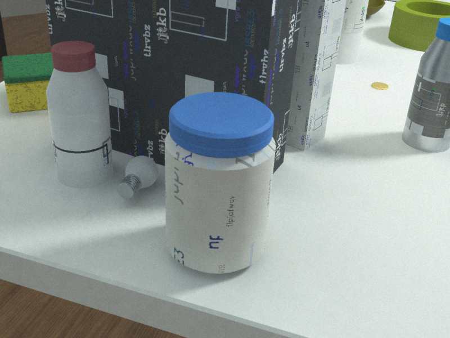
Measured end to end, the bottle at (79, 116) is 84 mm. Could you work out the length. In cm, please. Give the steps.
True size = 8.4 cm (given)
Answer: 8.4 cm
